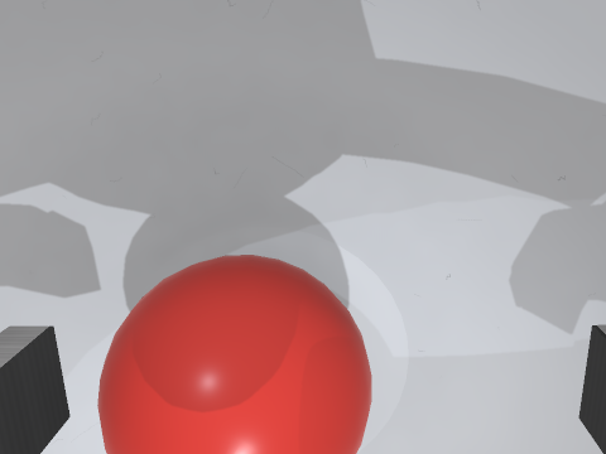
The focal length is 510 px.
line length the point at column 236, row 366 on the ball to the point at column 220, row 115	52 mm
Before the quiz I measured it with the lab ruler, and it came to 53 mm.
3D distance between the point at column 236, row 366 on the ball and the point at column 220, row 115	53 mm
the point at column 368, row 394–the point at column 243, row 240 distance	53 mm
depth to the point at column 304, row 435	90 mm
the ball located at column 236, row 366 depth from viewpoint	89 mm
